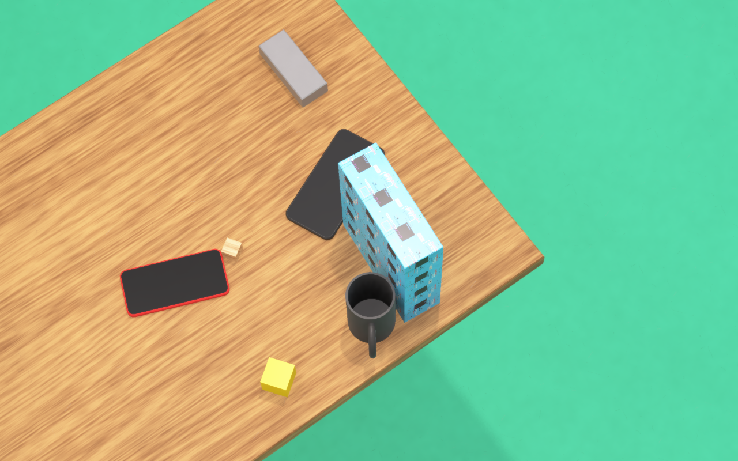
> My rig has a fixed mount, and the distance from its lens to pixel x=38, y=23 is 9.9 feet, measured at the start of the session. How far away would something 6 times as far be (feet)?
59.4 feet.
